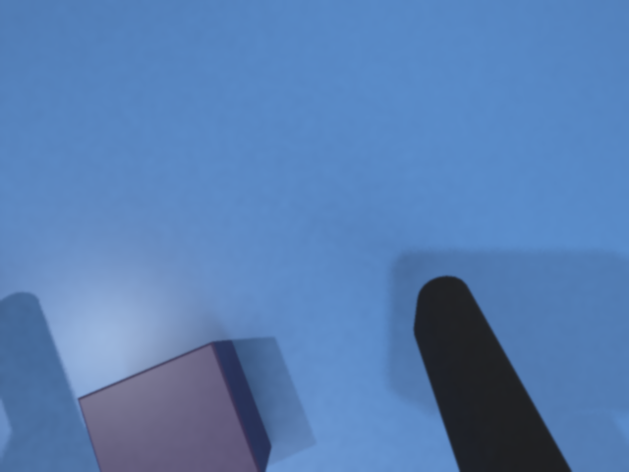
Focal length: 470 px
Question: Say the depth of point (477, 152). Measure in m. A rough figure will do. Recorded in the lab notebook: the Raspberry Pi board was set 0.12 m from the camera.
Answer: 0.14 m.

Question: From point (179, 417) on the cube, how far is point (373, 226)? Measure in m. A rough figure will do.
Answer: 0.07 m.

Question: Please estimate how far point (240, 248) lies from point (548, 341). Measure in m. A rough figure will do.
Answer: 0.09 m.

